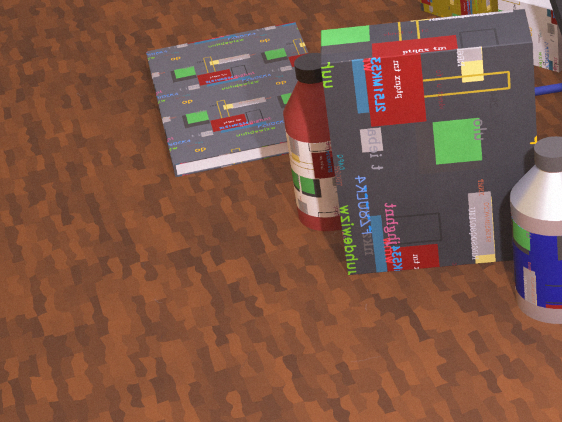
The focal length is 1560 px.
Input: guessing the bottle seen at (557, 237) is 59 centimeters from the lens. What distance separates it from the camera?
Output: ~119 centimeters
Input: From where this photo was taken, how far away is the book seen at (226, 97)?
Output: ~157 centimeters
